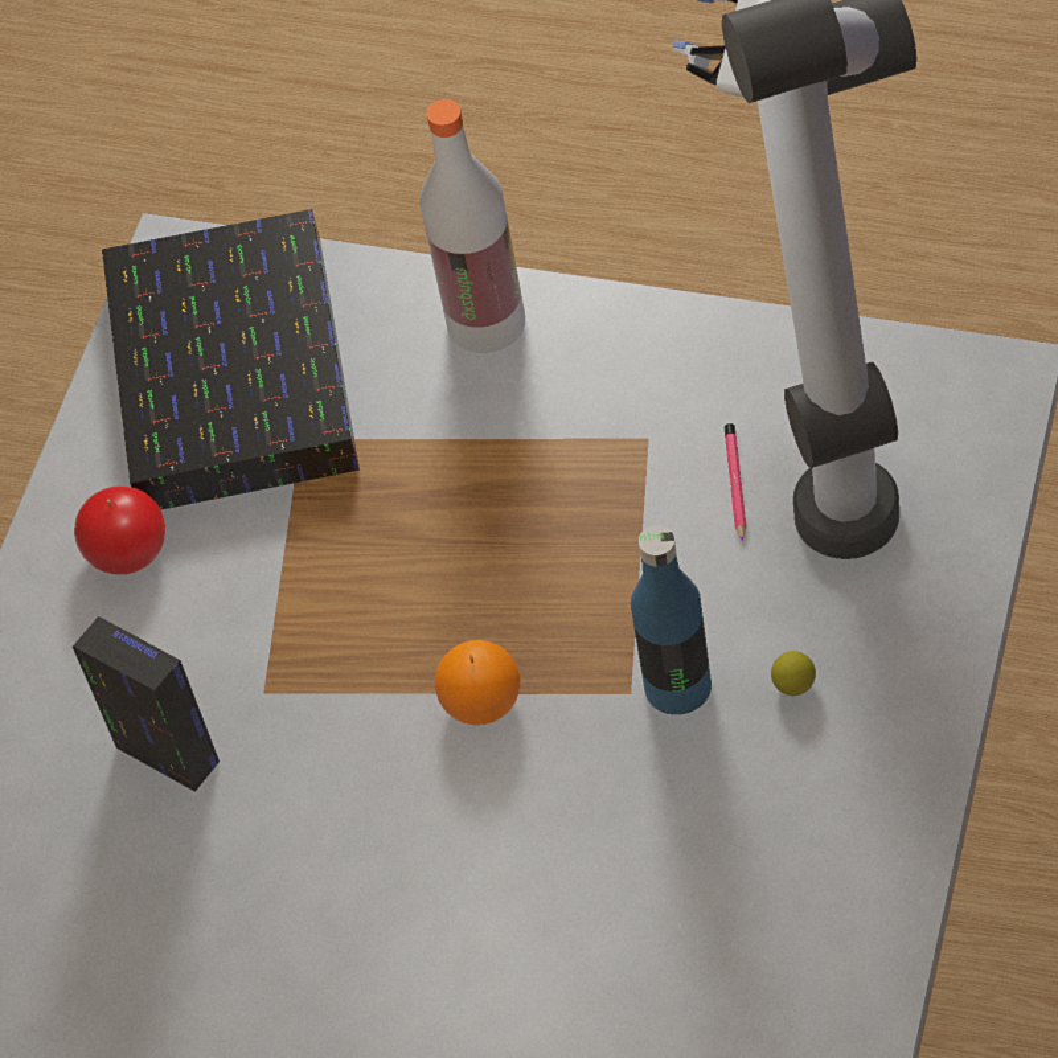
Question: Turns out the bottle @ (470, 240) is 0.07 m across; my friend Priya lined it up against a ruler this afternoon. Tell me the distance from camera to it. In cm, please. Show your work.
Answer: Actual span = 7.0 cm (as stated)
Edges: (425, 234), (507, 217)
Span in pixels = sqrt((507 - 425)**2 + (234 - 217)**2) = 84 px
Focal length ~ 3230 px
Distance = focal length * actual span / span in pixels = 3230 * 7.0 / 84 = 269.2 cm
